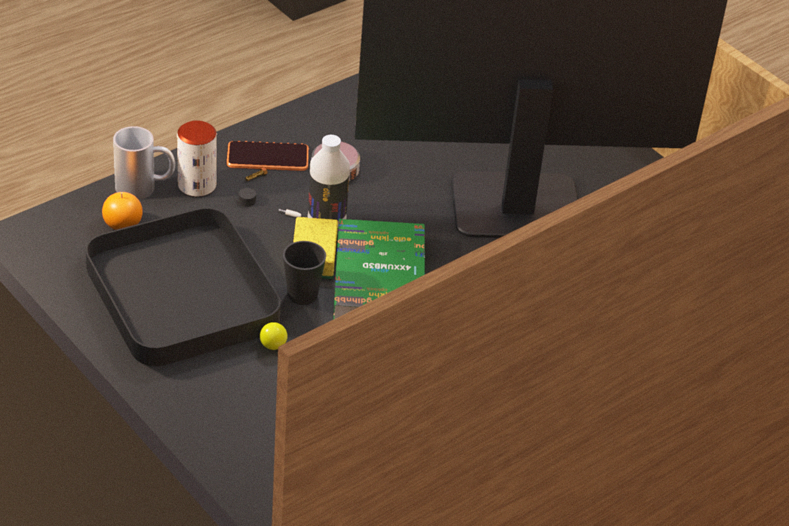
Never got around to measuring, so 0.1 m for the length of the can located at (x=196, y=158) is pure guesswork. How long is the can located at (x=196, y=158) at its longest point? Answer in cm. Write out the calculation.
Distance from the camera ≈ 318.5 cm
Edges: (196, 120), (196, 196)
Size in pixels = 196 - 120 = 76 px
Focal length ≈ 1860 px
Physical size = distance from the camera * size in pixels / focal length = 318.5 * 76 / 1860 = 13.0 cm
